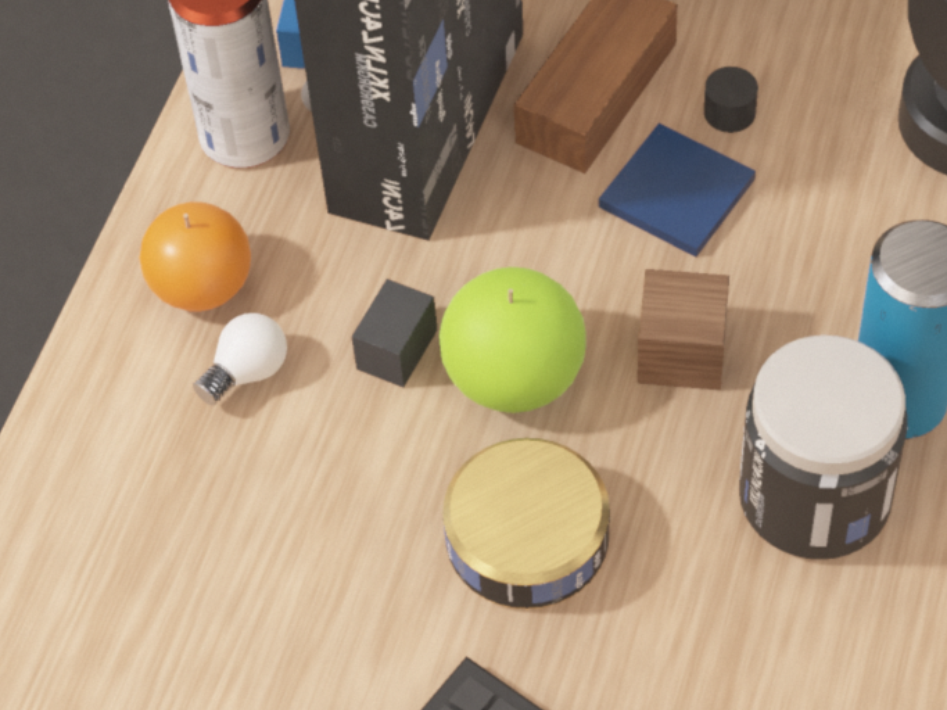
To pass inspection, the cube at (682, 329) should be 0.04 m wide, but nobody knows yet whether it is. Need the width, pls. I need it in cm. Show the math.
Depth ≈ 125.6 cm
Endpoints: (639, 326), (724, 332)
Apparent size = √((724 - 639)² + (332 - 326)²) = 85 px
Focal length ≈ 2370 px
Physical size = depth × apparent size / focal length = 125.6 × 85 / 2370 = 4.5 cm
